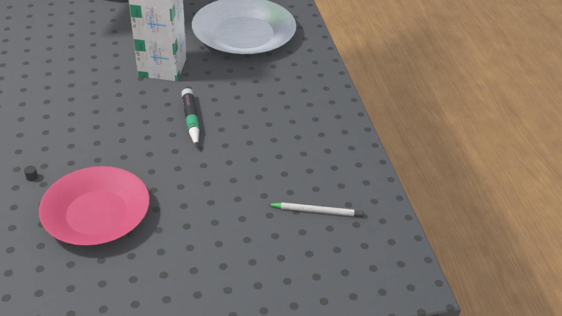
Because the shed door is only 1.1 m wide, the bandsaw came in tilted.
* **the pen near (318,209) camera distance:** 0.946 m
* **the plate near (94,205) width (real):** 0.141 m
